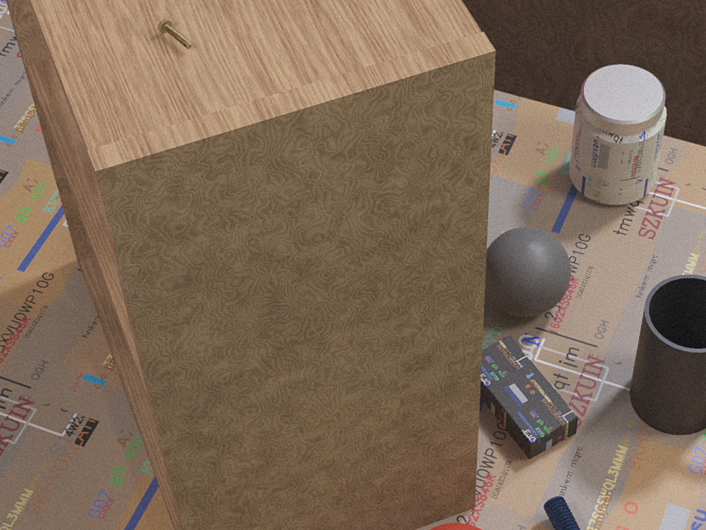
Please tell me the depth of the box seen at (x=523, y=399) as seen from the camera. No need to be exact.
113cm
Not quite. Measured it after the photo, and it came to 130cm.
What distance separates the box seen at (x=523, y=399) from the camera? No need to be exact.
130cm
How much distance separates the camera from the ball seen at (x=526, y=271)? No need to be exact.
133cm
